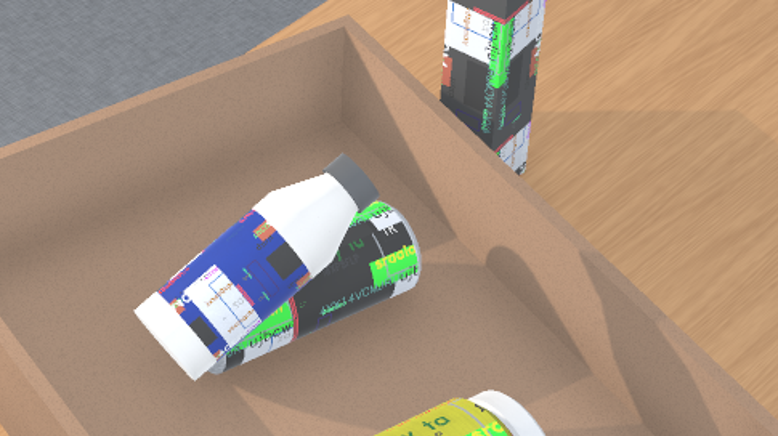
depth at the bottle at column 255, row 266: 106.7 cm
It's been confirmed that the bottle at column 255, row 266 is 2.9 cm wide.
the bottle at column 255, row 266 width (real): 2.9 cm
